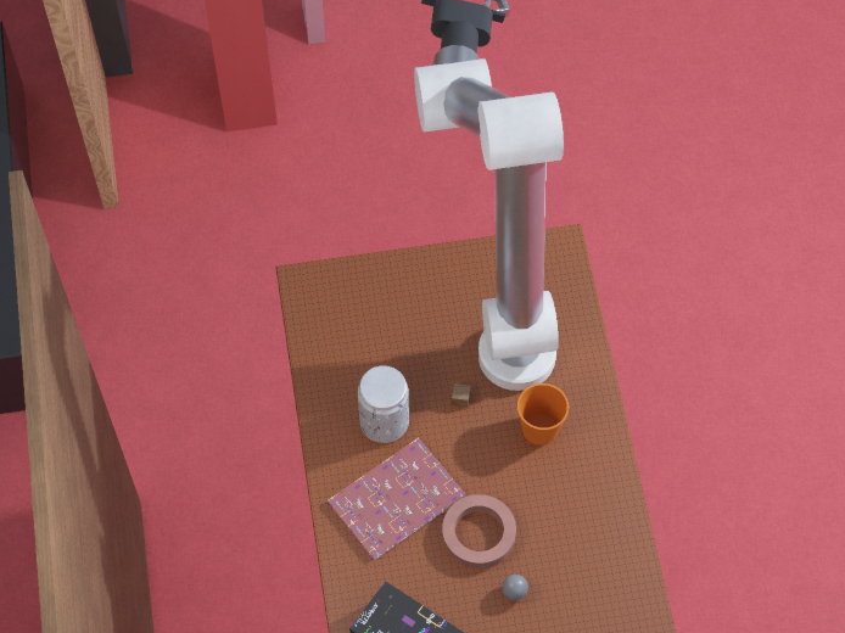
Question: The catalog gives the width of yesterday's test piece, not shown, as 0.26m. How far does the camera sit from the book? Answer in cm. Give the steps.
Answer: Real span ≈ 12.3 cm
Endpoints: (375, 467), (418, 529)
Apparent span = sqrt((418 - 375)^2 + (529 - 467)^2) = 75 px
Focal length ≈ 1830 px
Depth = focal length * real span / apparent span = 1830 * 12.3 / 75 = 300.1 cm
